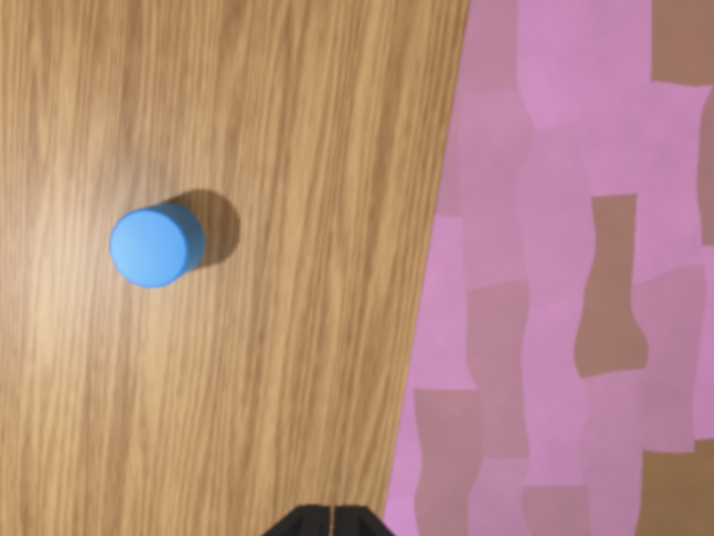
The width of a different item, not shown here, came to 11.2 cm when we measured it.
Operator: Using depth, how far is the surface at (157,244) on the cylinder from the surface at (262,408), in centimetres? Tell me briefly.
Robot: Straight line: 11.5 centimetres.
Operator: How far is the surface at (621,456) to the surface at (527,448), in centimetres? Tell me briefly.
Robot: Roughly 5.3 centimetres in a straight line.
